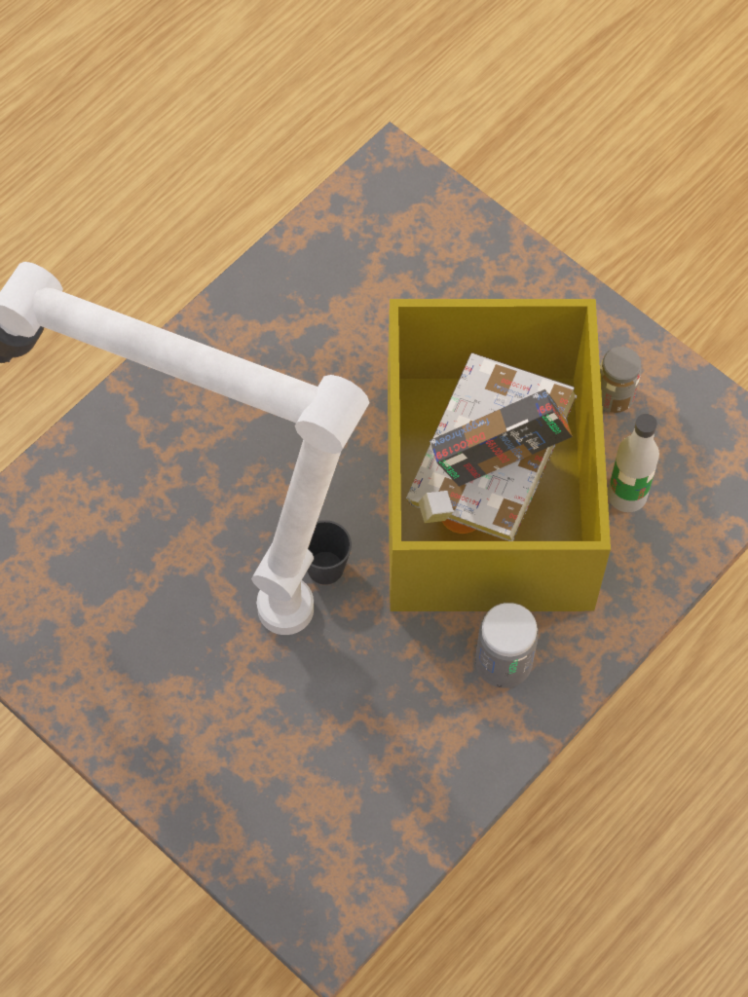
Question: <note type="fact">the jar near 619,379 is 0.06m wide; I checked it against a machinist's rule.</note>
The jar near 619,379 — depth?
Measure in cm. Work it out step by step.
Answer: Actual size = 6.0 cm (as stated)
Endpoints: (601, 379), (638, 379)
Size in the image = 638 − 601 = 37 px
Focal length ≈ 2130 px
Depth = focal length × actual size ÷ size in the image = 2130 × 6.0 ÷ 37 = 345.4 cm
